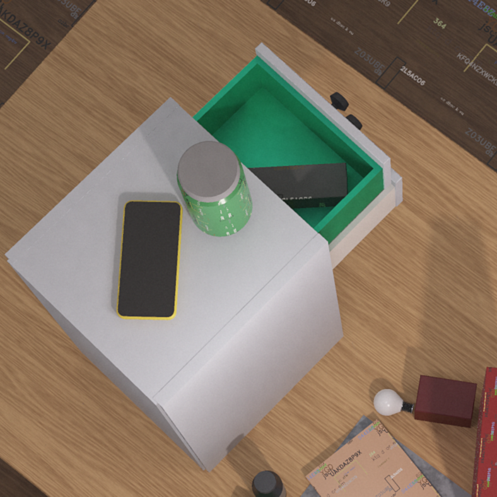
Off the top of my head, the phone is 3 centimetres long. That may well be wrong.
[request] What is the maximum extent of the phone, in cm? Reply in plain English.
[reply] Around 15 centimetres, longest side.
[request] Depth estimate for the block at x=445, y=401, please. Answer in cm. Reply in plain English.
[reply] 255 centimetres from the camera.
